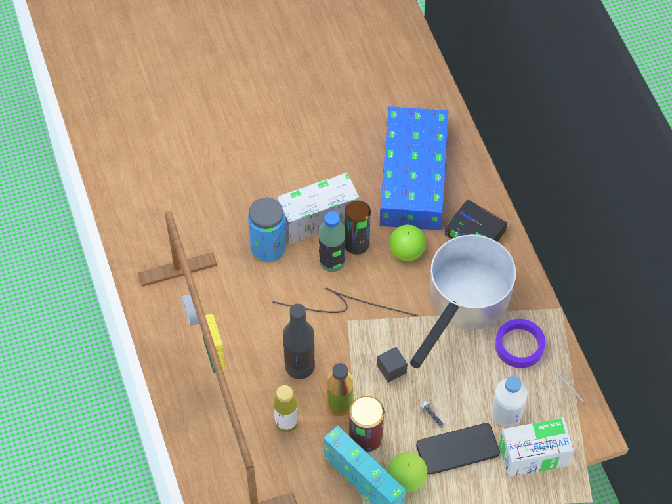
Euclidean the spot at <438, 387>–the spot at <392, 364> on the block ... 0.11 metres.
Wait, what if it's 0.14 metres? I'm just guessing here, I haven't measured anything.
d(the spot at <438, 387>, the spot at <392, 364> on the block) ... 0.11 metres.
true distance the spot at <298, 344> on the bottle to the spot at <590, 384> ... 0.59 metres.
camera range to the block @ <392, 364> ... 3.15 metres.
